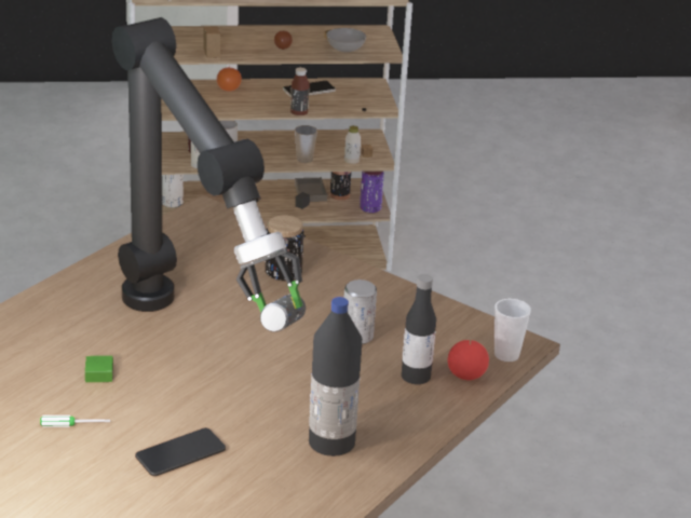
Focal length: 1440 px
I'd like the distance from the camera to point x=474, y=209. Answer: That's 5.09 m.
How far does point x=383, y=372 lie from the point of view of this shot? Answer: I'd say 2.9 m.
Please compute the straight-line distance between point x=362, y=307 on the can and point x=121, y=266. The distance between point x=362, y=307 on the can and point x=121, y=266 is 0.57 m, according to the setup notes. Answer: The answer is 0.57 m.
